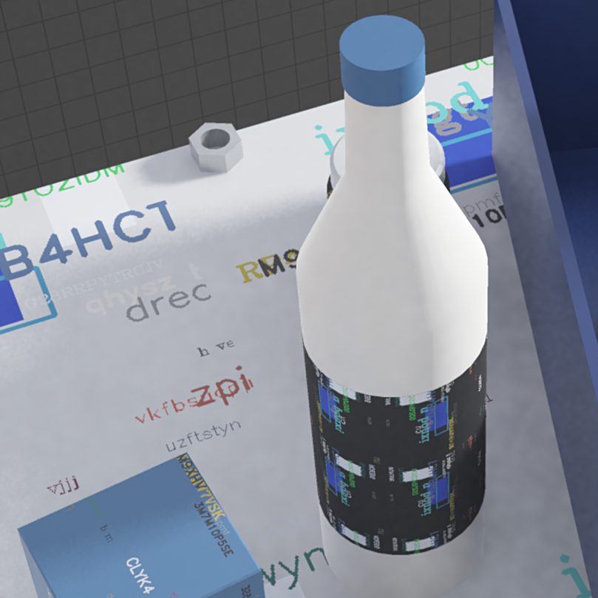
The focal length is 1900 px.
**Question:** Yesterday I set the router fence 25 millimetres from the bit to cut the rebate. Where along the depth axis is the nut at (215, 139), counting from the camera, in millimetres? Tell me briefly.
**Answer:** Roughly 1065 millimetres from the viewpoint.

